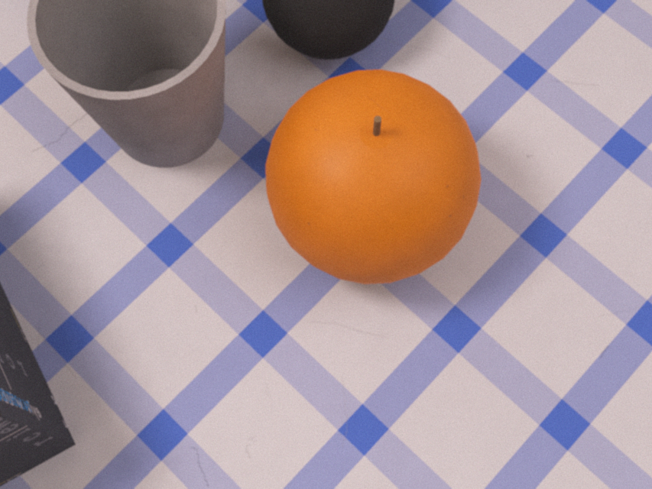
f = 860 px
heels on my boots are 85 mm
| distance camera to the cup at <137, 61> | 372 mm |
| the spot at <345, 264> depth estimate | 306 mm |
